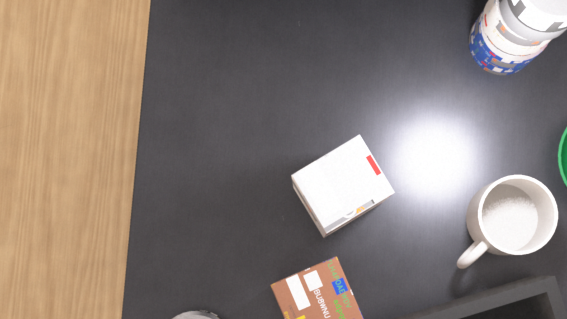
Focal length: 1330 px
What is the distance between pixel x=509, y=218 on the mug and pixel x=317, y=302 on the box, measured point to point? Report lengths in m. A straight line from pixel x=509, y=218 on the mug to pixel x=317, y=302 on the box would be 0.3 metres long.
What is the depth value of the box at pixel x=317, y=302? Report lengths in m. The depth of the box at pixel x=317, y=302 is 1.25 metres.
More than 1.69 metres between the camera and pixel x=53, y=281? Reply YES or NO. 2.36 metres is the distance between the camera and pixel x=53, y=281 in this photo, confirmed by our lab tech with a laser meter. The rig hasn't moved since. YES
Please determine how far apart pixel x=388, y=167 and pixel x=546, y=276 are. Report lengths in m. The Euclidean distance from pixel x=388, y=167 to pixel x=546, y=276 measures 0.22 metres.
